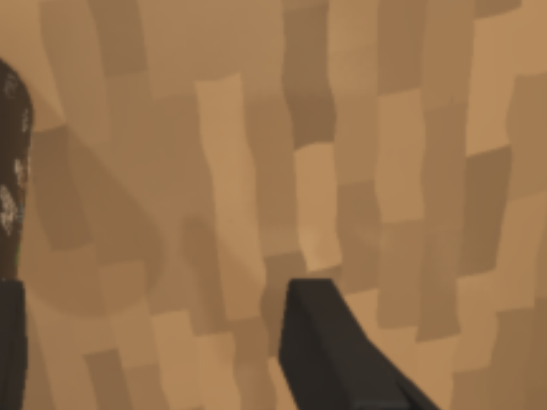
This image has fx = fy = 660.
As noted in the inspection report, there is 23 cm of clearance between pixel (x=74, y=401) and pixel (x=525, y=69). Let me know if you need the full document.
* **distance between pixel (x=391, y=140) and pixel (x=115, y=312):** 13 cm
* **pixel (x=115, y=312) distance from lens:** 28 cm
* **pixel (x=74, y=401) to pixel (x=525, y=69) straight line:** 23 cm
